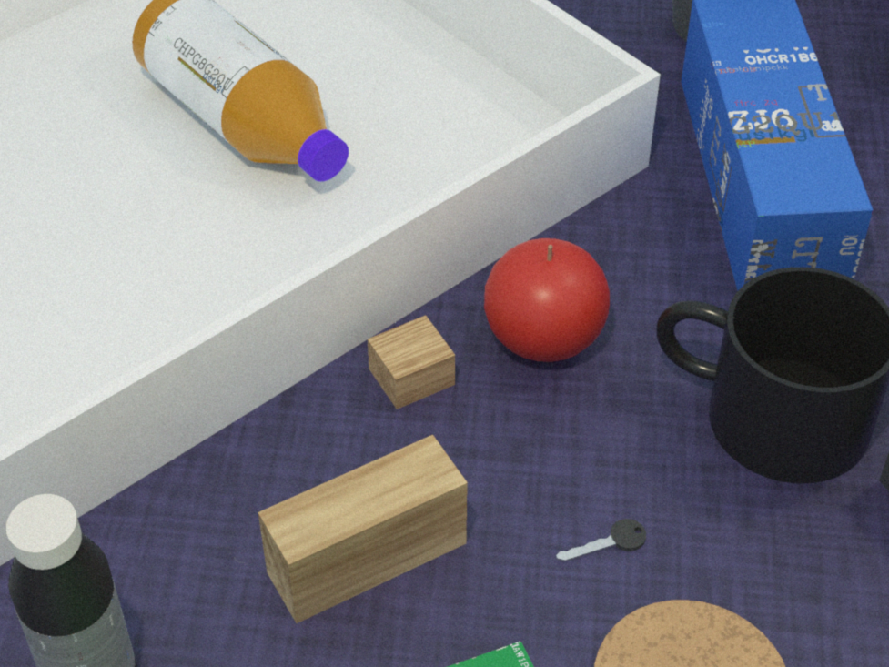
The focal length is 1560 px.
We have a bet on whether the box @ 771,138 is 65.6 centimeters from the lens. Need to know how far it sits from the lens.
~90.8 centimeters
